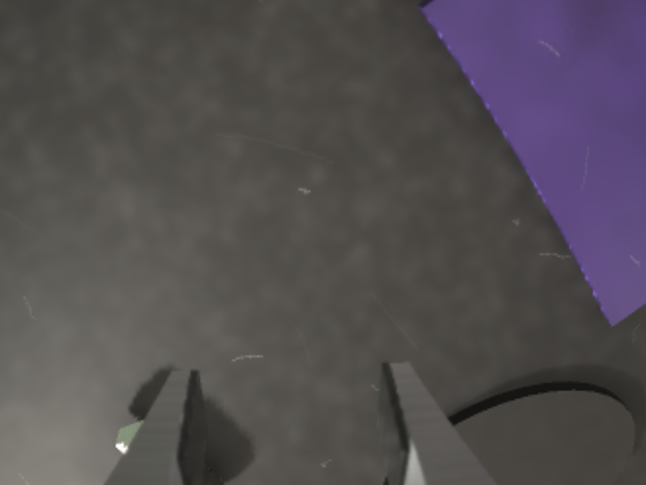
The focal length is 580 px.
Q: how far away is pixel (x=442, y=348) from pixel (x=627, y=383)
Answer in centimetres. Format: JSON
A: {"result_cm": 7.3}
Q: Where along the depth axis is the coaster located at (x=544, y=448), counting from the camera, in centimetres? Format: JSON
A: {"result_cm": 17.6}
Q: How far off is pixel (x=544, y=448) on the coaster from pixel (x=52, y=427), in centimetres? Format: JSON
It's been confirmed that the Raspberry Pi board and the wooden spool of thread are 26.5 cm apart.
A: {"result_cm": 15.9}
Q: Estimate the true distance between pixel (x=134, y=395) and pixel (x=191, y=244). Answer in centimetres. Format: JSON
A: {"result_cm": 5.4}
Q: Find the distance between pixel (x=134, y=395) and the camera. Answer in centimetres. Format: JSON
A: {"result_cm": 15.5}
